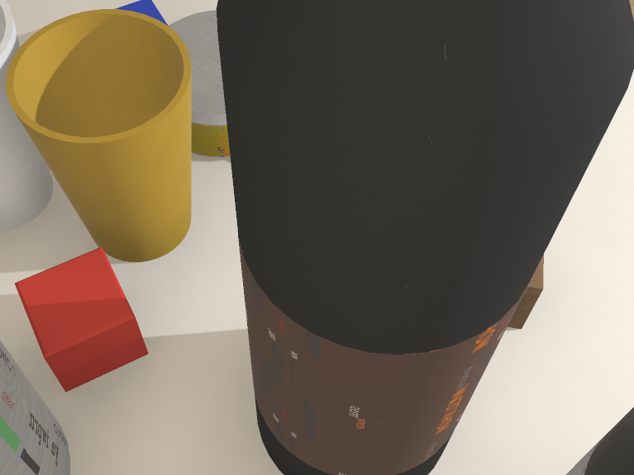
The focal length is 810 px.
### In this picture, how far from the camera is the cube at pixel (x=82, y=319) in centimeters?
34.1

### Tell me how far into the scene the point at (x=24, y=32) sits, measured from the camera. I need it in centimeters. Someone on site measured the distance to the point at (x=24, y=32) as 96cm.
96

